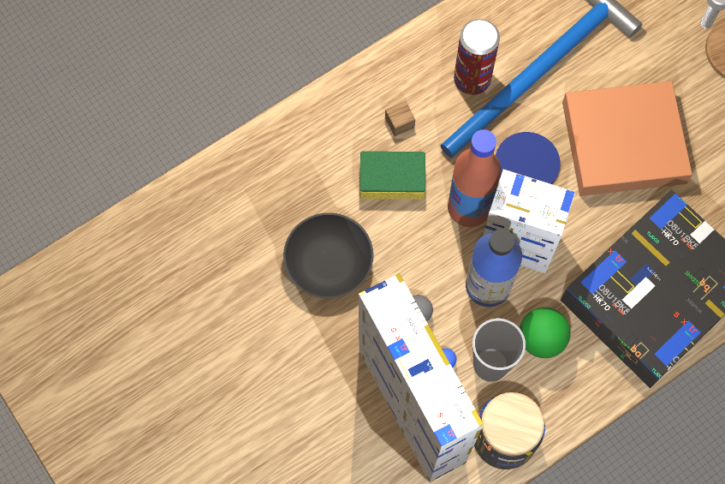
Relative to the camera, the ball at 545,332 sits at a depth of 1.71m.
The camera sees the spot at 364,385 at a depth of 1.75m.
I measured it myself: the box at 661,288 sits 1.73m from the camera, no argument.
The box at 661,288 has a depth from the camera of 1.73m.
